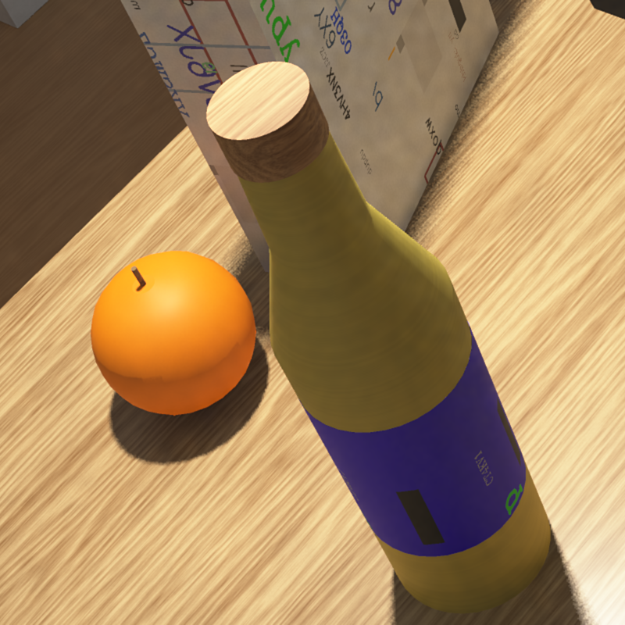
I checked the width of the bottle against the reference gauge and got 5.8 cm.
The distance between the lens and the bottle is 48.4 cm.
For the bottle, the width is 5.8 cm.
